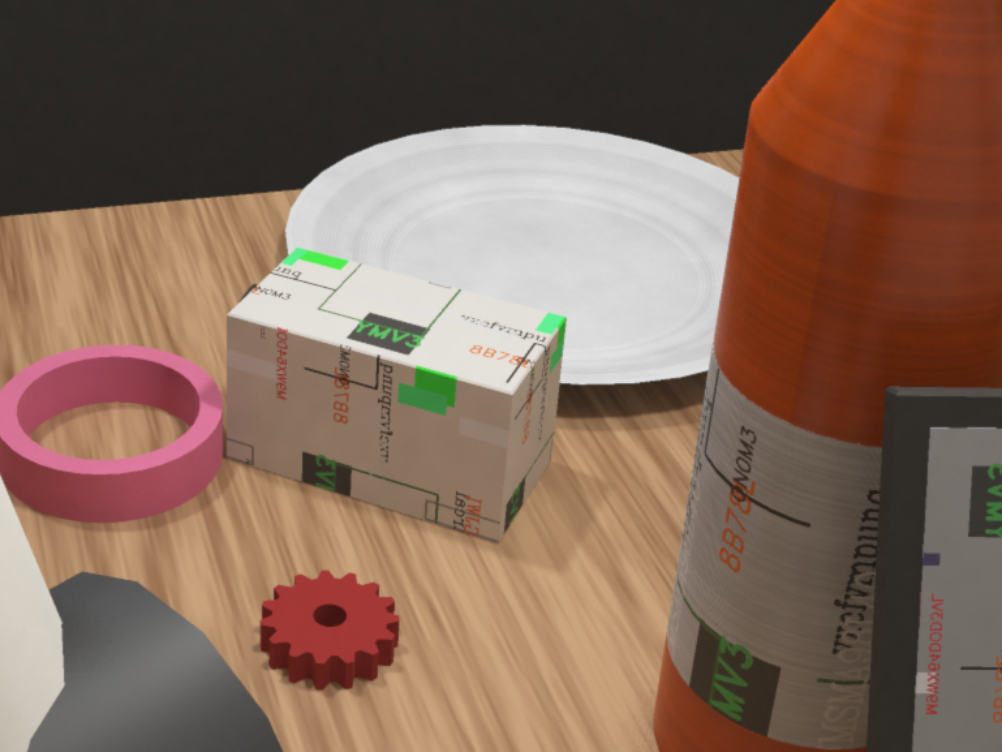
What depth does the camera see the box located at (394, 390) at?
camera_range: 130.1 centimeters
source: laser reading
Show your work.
Distance from the camera ≈ 130.1 cm (your figure)
So the depth is 130.1 cm.
